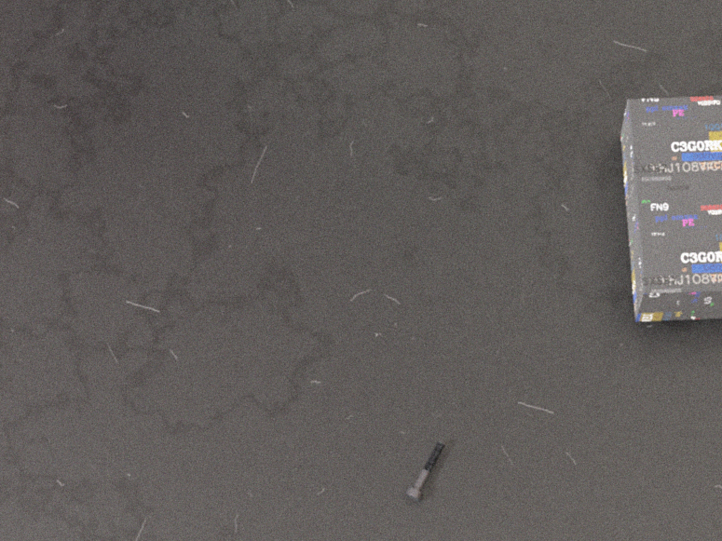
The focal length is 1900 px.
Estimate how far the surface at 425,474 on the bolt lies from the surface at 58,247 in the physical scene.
0.197 metres
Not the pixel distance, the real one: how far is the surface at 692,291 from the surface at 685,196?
0.043 metres
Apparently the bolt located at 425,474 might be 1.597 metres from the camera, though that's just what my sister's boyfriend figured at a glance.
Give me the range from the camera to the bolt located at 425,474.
0.809 metres
